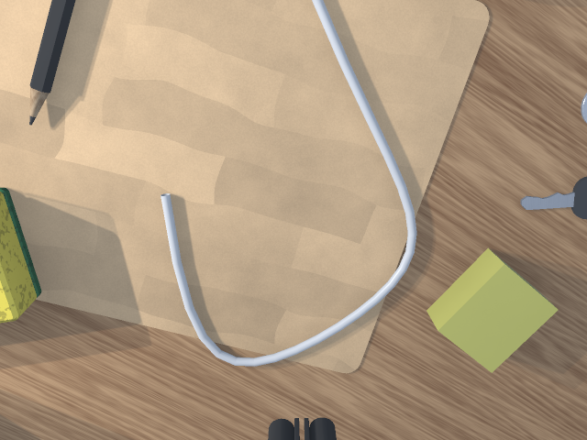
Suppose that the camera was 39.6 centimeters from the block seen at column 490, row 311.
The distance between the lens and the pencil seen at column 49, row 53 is 35 centimeters.
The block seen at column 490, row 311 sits 39.6 centimeters from the camera.
